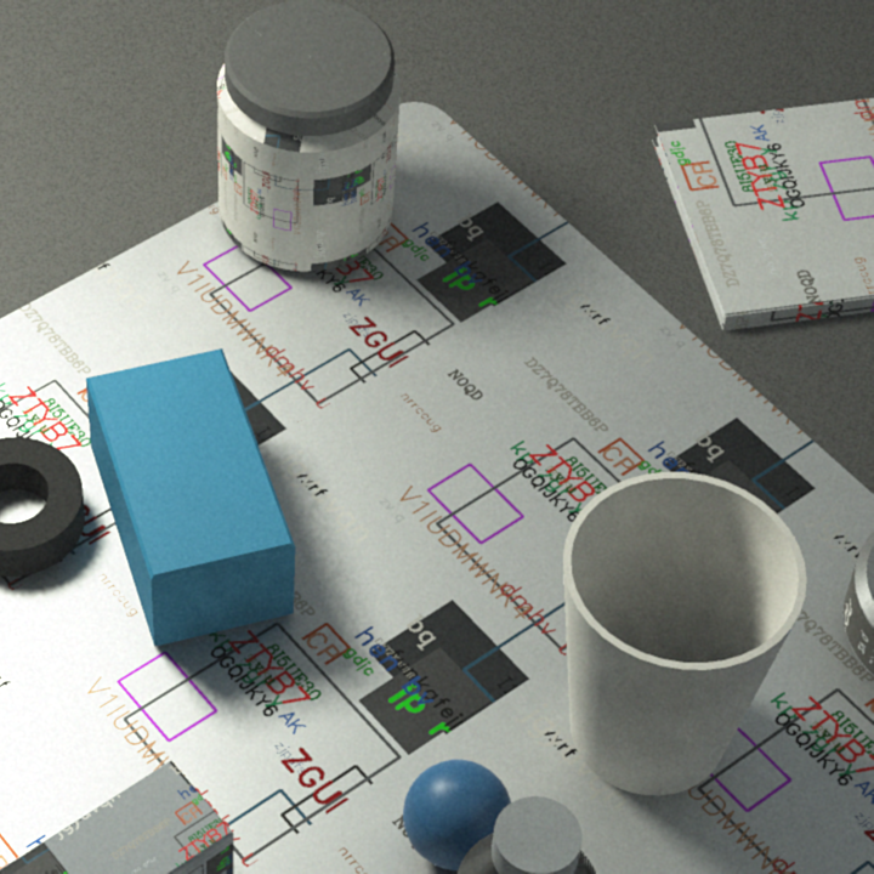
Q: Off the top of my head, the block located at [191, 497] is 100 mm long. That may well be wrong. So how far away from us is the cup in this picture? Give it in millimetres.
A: Roughly 1058 mm
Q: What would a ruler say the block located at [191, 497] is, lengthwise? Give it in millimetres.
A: Roughly 119 mm
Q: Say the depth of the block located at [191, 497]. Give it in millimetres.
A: Roughly 1078 mm
